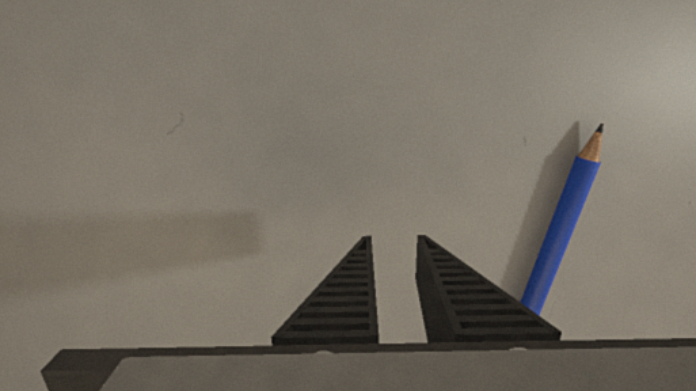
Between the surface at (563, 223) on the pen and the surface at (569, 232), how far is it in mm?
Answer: 5
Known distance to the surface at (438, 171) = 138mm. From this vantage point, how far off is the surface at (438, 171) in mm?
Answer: 138
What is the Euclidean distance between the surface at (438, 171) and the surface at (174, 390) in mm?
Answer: 106
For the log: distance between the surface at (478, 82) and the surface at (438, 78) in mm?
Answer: 15
